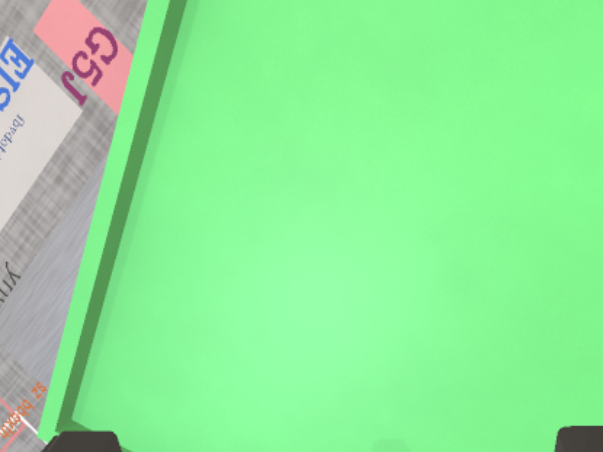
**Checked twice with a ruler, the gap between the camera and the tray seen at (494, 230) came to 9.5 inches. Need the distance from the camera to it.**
9.5 inches

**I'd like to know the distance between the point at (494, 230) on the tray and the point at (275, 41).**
Approximately 5.2 inches

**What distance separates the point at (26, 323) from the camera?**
Approximately 13.6 inches

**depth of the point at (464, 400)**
Approximately 10.3 inches

